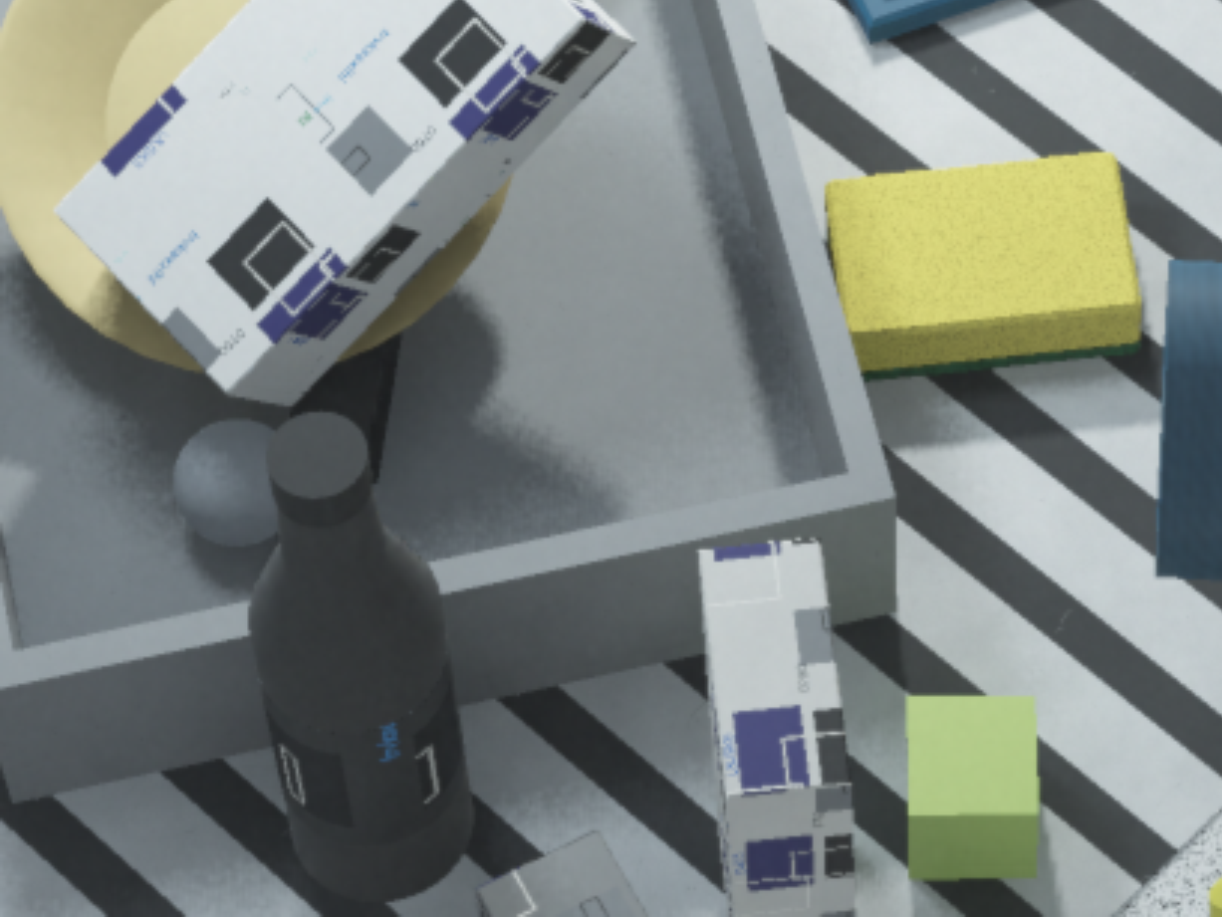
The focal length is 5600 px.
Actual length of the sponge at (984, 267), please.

0.1 metres.

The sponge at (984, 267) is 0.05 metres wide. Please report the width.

0.05 metres

